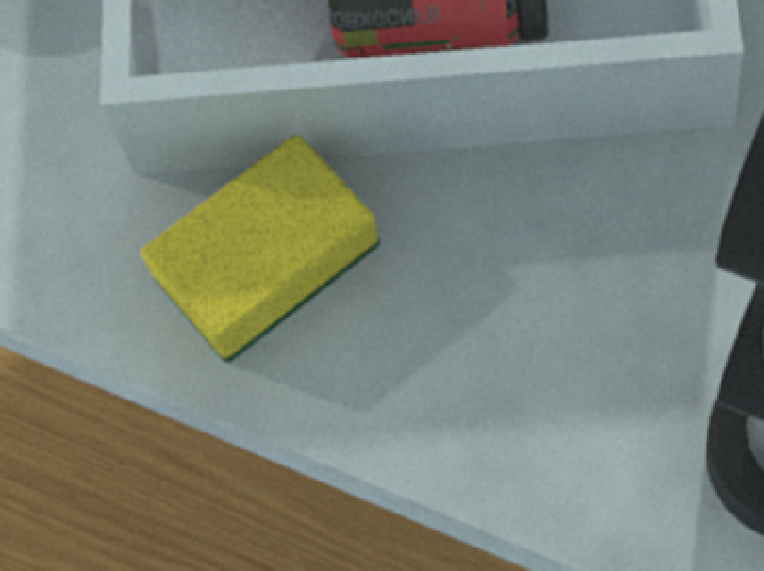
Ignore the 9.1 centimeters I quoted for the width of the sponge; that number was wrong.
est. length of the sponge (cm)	9.6
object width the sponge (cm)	6.7
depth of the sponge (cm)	89.6
